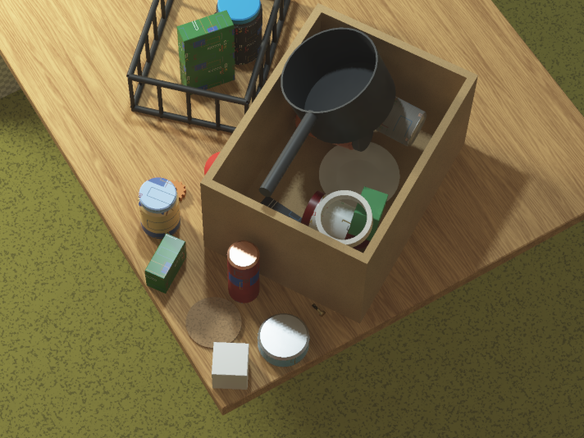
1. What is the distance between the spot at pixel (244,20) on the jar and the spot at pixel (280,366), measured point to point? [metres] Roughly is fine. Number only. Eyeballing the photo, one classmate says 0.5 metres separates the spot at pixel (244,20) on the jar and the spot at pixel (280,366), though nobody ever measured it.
0.6
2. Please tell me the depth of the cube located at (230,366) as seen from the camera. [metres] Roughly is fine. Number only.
2.8
